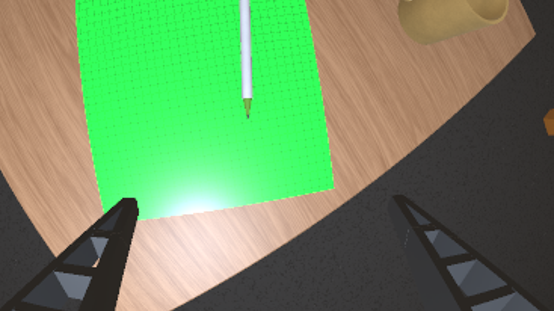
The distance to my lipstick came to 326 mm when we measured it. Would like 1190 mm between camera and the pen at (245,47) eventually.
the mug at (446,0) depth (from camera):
251 mm
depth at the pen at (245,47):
302 mm
